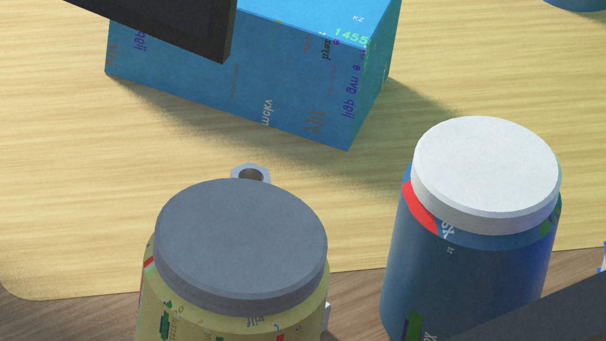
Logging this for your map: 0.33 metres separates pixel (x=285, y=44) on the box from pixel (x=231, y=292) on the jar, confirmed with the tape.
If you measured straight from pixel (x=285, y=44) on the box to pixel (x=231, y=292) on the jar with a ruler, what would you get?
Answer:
The direct distance between pixel (x=285, y=44) on the box and pixel (x=231, y=292) on the jar works out to 0.33 metres.
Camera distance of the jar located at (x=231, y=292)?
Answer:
The camera is separated from the jar located at (x=231, y=292) by 1.76 metres.
